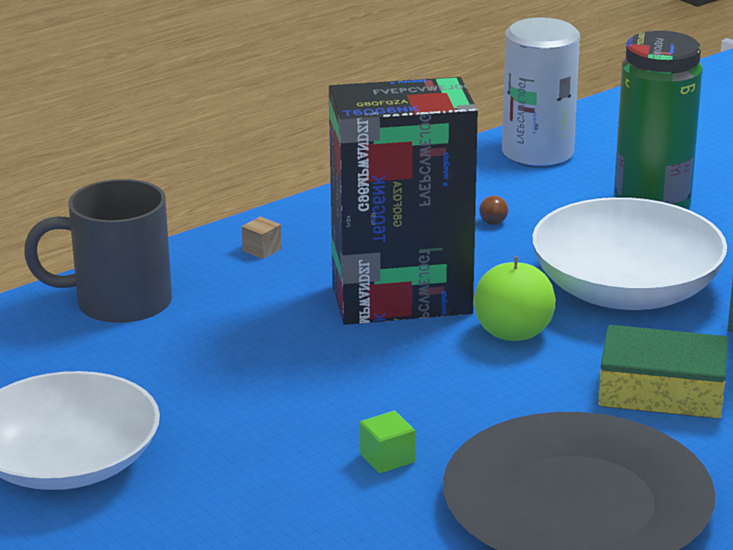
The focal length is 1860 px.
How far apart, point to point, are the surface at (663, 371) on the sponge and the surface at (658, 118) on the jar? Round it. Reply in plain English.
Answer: I'd say 0.3 m.
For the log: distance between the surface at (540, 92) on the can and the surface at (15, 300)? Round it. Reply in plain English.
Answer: 0.5 m
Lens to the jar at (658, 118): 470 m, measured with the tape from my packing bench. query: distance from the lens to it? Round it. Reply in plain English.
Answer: It looks closer to 1.5 m, so I'd double-check that 470 m.
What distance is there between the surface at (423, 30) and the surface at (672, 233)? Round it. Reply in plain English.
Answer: About 2.2 m.
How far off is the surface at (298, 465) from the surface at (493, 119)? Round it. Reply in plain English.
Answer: Estimated: 2.1 m.
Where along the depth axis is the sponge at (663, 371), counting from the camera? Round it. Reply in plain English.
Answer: Its depth is about 1.3 m.
